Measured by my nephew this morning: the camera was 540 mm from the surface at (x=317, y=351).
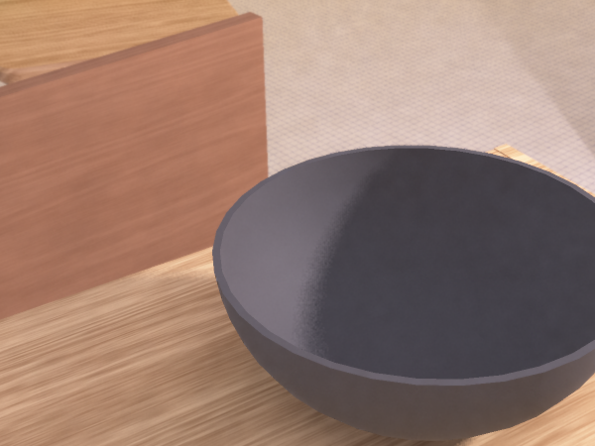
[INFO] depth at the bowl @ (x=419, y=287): 585 mm
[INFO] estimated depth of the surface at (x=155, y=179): 1301 mm
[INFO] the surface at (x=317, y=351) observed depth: 540 mm
